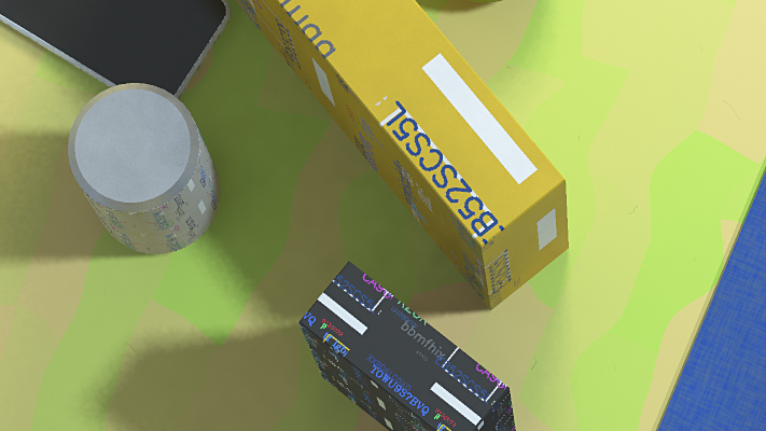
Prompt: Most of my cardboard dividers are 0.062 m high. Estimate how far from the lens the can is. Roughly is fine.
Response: 2 m.

